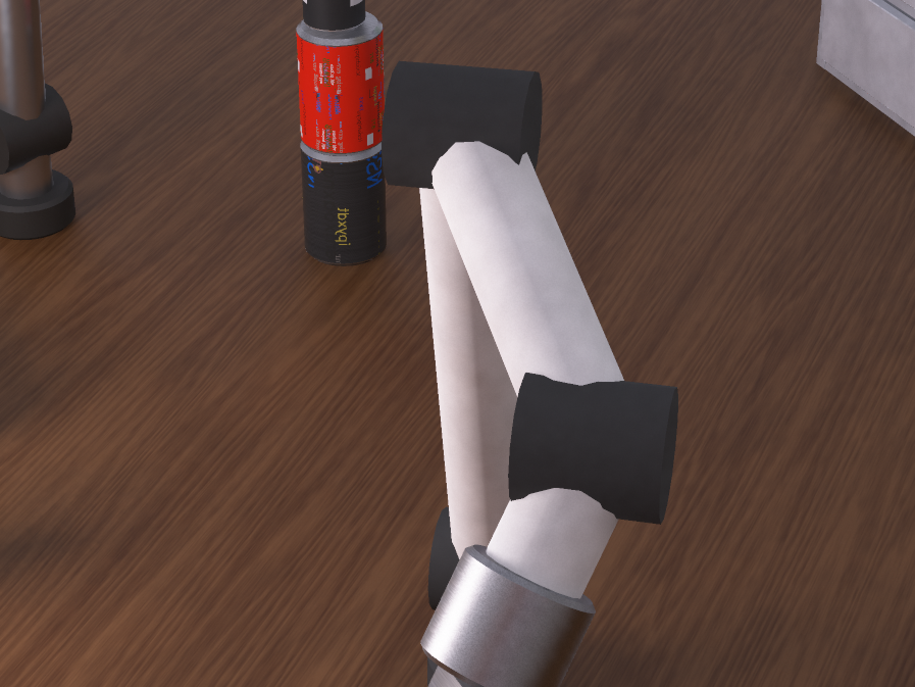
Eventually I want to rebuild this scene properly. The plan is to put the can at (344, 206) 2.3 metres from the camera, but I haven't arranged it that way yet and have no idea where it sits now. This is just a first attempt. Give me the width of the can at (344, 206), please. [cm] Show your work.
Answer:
Depth ≈ 198.3 cm
Edges: (303, 204), (384, 202)
Apparent size = √((384 − 303)² + (204 − 202)²) = 81 px
Focal length ≈ 2250 px
Actual size = depth × apparent size ÷ focal length = 198.3 × 81 ÷ 2250 = 7.1 cm
